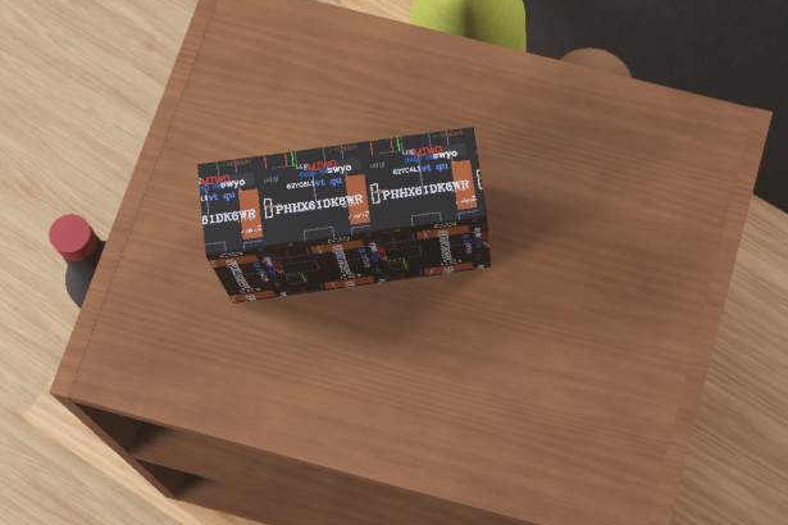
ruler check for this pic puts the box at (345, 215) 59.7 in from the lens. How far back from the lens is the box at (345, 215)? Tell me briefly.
The box at (345, 215) has a depth from the camera of 59.7 in.

